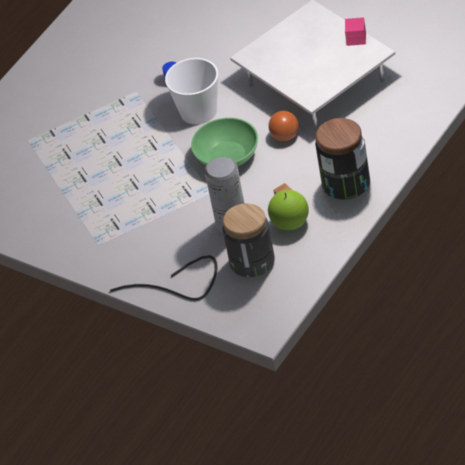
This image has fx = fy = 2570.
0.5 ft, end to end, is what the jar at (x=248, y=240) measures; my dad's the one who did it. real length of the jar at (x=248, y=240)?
0.5 ft.

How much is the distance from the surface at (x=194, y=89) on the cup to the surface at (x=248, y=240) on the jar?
Approximately 1.9 ft.

